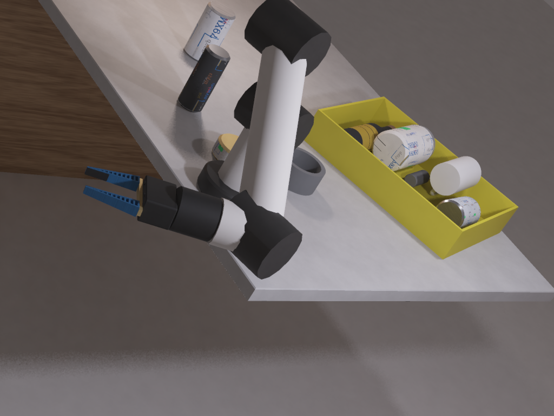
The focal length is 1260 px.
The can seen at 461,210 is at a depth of 2.6 meters.
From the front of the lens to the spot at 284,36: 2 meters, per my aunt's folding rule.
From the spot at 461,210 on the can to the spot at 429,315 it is 1.3 meters.
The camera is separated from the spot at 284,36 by 2 meters.
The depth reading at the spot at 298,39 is 2 meters.
